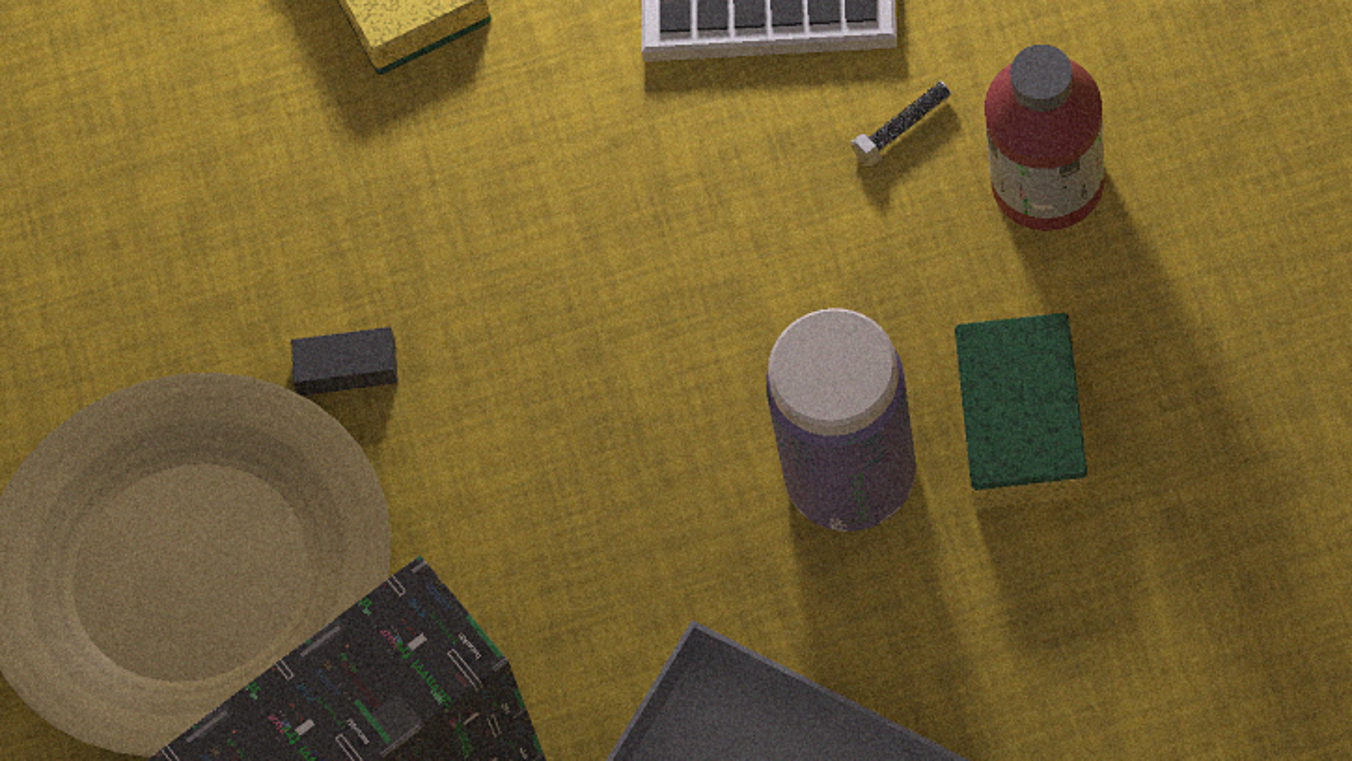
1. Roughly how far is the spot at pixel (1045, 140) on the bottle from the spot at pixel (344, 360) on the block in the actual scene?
Roughly 36cm.
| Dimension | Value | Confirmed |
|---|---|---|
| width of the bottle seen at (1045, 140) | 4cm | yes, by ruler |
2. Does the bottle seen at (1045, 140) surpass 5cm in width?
no
